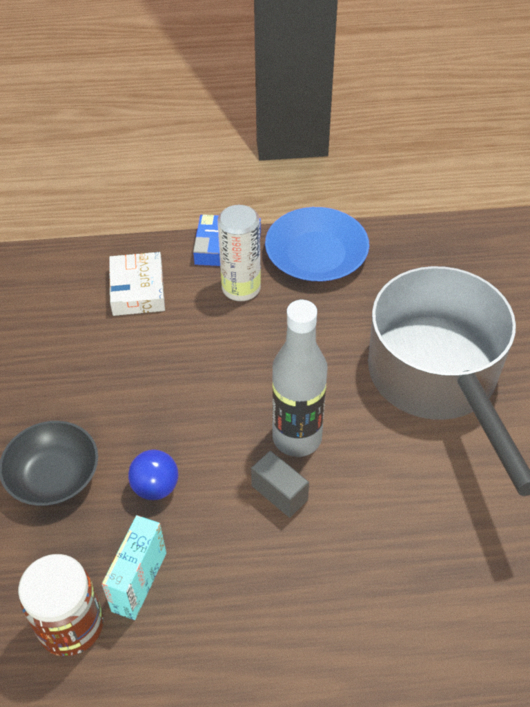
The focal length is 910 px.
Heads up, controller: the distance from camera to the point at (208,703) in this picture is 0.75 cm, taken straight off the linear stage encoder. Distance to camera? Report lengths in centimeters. I think there's been a mix-up: it looks like 90.5 cm, not 0.75 cm.
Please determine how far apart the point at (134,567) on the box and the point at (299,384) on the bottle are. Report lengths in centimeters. 25.4 cm
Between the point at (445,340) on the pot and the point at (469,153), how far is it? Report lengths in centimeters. 148.9 cm
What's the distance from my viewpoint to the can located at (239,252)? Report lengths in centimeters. 115.4 cm
